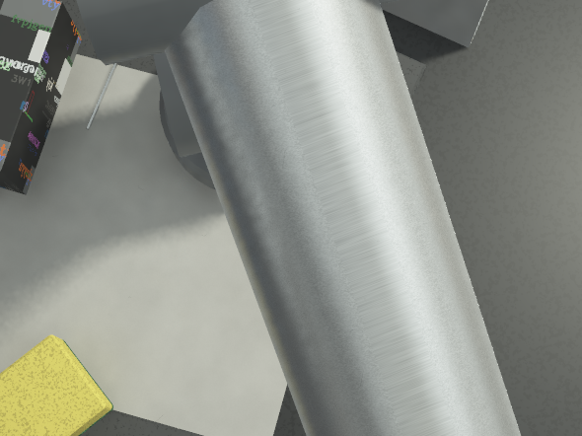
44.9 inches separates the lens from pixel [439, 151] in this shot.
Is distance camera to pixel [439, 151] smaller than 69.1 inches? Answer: yes
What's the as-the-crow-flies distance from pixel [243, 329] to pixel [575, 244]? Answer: about 22 inches
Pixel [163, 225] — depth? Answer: about 26.1 inches
